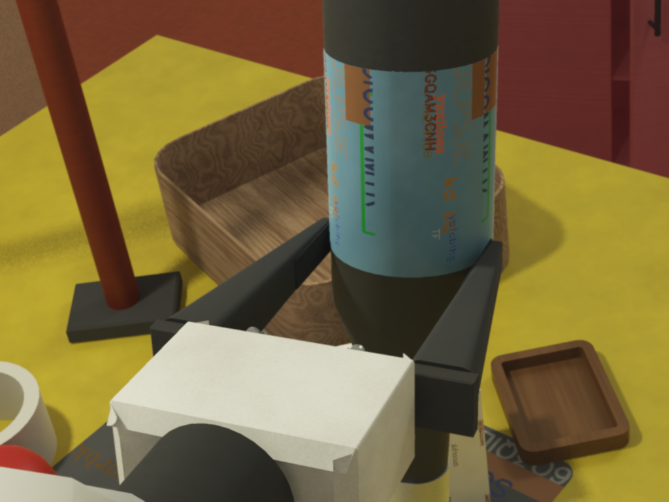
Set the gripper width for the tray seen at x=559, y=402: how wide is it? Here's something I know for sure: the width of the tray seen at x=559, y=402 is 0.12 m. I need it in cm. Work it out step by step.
Actual span ≈ 12.0 cm (from the question)
So the width is 12.0 cm.
